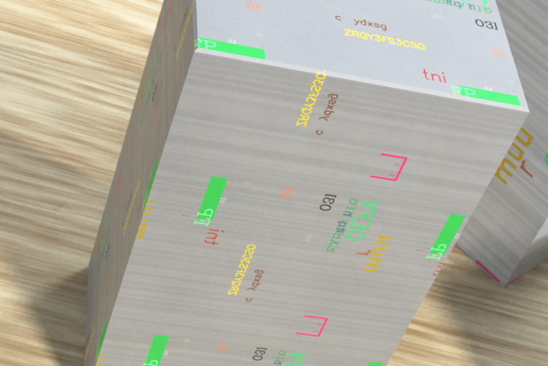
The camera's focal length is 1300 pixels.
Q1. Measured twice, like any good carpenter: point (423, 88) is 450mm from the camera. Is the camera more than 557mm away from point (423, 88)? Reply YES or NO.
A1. NO.

